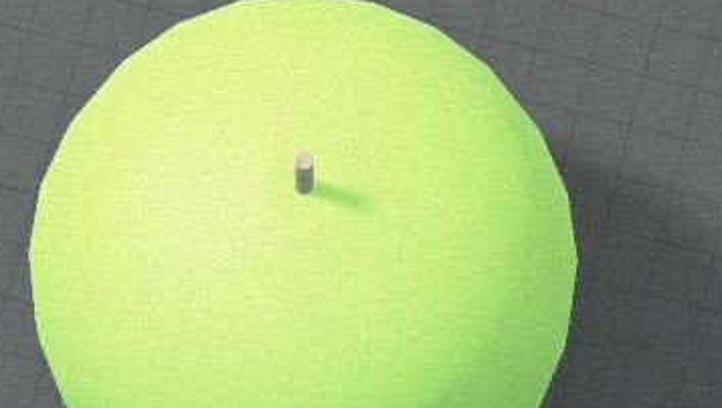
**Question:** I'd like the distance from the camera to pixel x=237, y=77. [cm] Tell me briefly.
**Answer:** Around 61.2 cm.

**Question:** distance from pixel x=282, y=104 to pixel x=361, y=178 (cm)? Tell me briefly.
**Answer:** Roughly 1.5 cm.

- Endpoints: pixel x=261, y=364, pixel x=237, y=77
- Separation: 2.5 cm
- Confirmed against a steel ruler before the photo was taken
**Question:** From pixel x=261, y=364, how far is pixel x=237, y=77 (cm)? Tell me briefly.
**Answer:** The answer is 2.5 cm.

